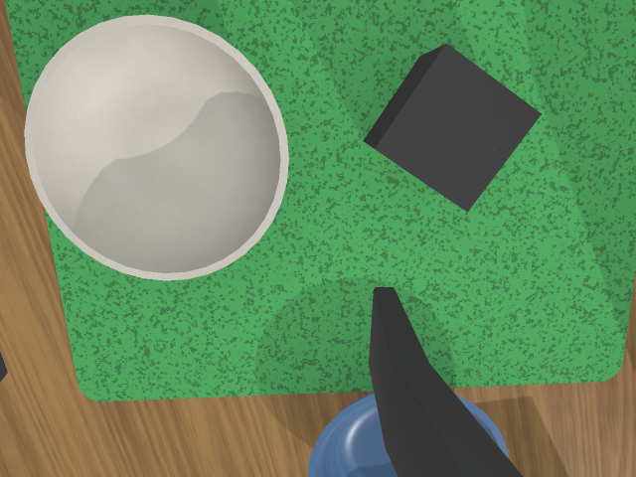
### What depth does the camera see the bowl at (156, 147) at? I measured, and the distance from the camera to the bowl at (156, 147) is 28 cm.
28 cm

